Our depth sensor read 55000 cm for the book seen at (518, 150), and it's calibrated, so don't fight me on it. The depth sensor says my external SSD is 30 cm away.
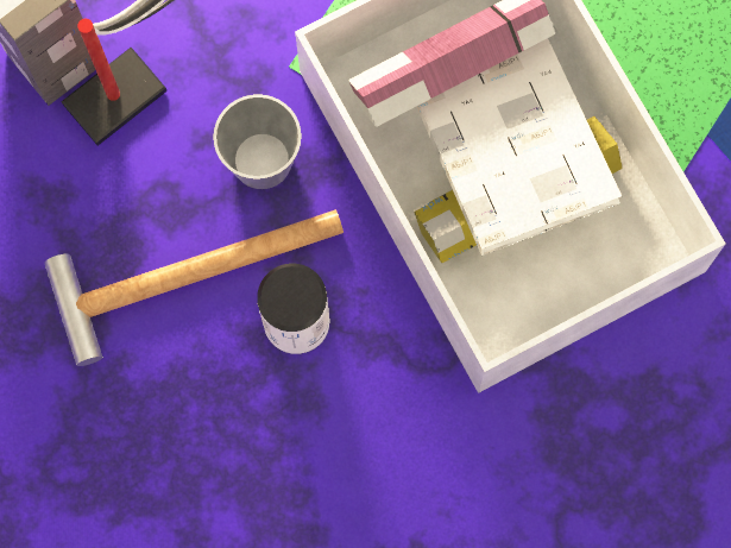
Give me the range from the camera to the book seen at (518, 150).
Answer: Roughly 197 cm. The 55000 cm figure must have the wrong number or unit.
